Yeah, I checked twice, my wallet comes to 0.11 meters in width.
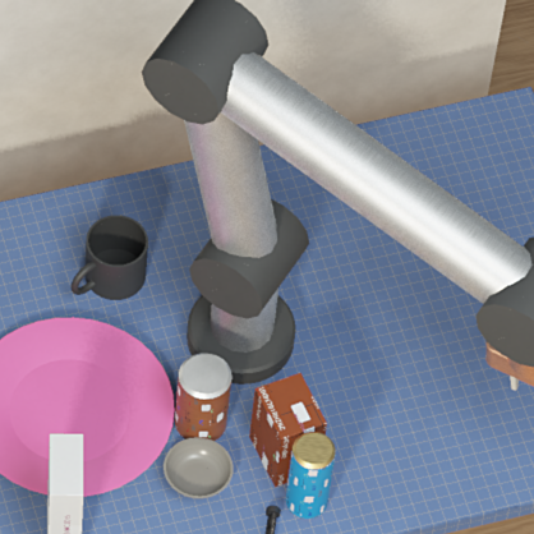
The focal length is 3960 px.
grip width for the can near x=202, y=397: 0.06 meters
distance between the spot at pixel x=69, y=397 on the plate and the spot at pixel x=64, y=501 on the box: 0.3 meters
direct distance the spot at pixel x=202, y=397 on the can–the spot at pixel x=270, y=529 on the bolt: 0.19 meters
